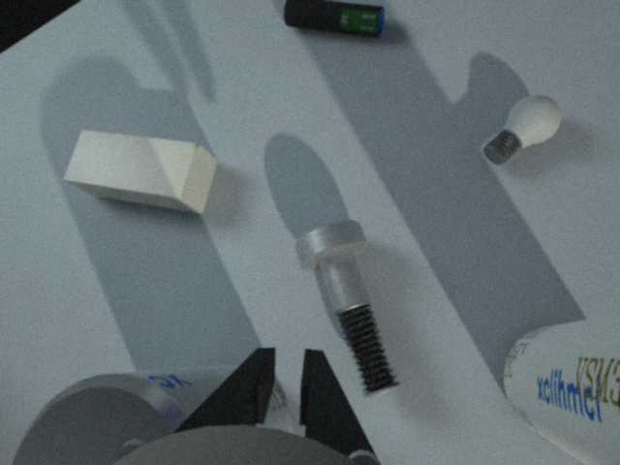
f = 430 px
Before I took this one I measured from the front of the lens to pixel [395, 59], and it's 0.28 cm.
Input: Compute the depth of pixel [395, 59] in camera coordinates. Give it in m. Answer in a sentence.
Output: I think there's been a mix-up: it looks like 0.275 m, not 0.28 cm.
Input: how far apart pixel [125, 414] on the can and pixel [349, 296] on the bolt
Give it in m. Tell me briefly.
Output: Approximately 0.112 m.
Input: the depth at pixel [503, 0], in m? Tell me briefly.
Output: Around 0.269 m.
